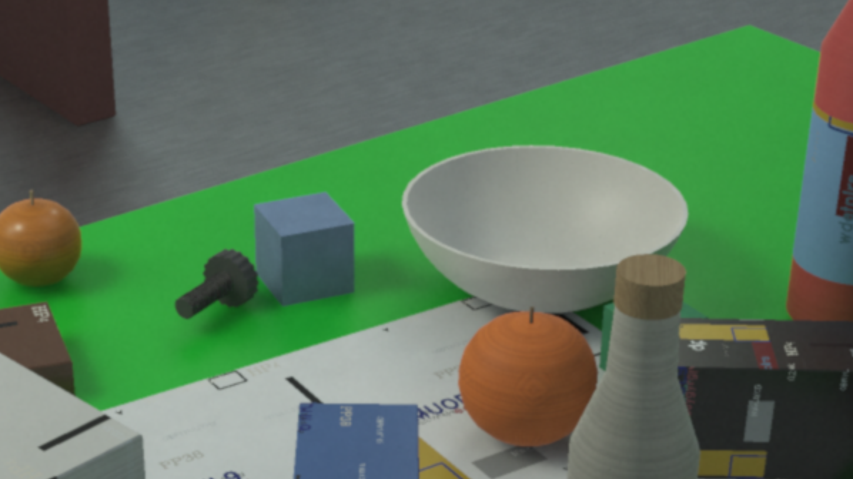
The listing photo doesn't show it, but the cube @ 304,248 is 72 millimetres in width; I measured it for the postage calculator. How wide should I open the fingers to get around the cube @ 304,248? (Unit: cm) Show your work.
Actual span ~ 7.2 cm (as stated)
So the width is 7.2 cm.
